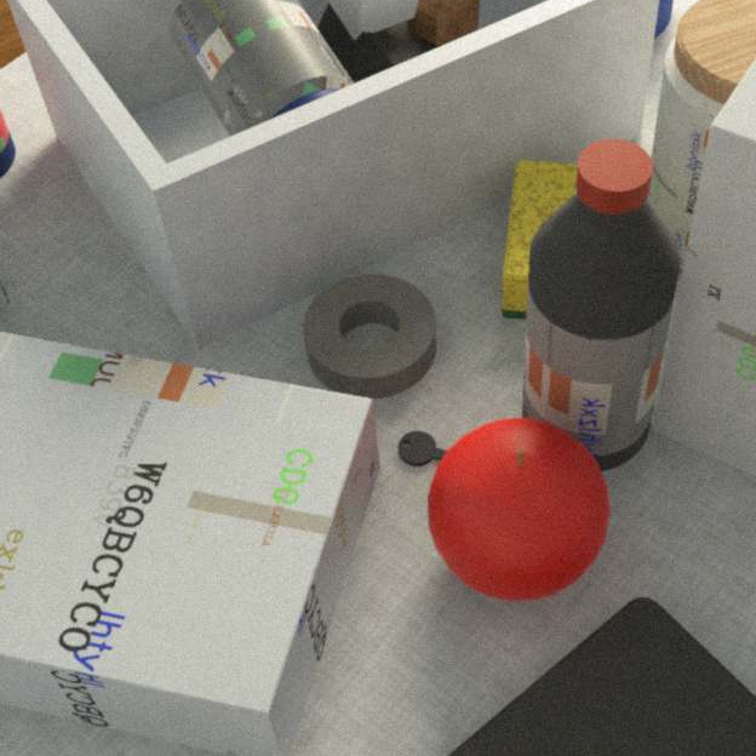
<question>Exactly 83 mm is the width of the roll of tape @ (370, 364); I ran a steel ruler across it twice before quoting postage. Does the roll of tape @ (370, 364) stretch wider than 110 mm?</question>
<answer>no</answer>
